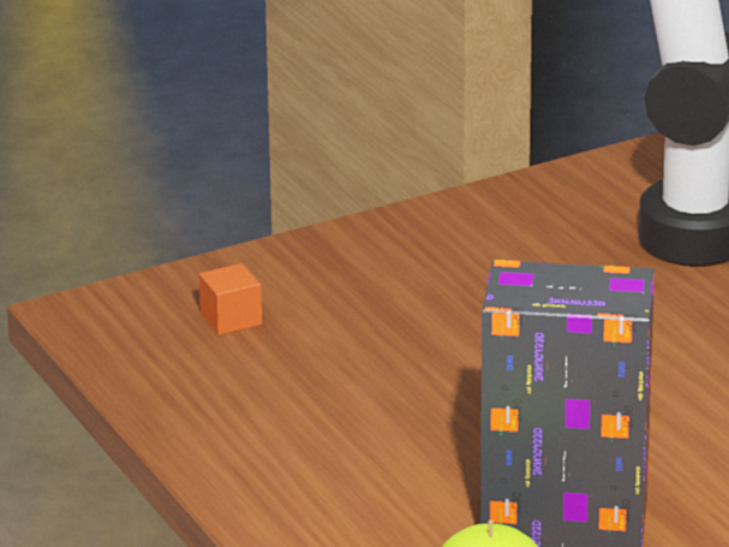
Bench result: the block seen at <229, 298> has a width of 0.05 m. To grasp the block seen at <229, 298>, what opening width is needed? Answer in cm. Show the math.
Actual span = 5.0 cm, as given
There's nothing to calculate: the width is 5.0 cm.
